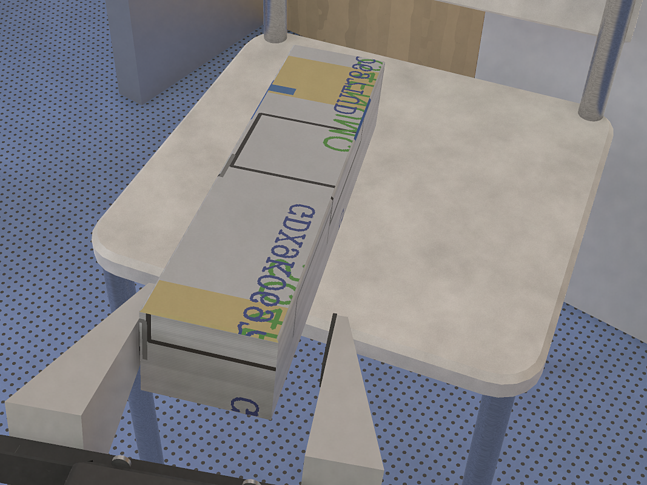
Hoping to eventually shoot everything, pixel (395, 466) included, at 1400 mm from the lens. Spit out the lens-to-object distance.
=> ~1279 mm.
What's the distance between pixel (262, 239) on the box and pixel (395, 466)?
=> ~1011 mm.
